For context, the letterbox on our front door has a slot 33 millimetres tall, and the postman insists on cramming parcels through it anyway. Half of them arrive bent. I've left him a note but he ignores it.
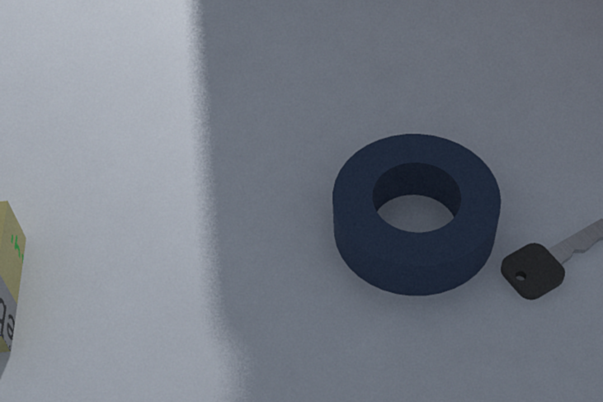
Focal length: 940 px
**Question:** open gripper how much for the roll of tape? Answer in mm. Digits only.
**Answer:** 59

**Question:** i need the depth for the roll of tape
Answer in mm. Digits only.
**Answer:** 323

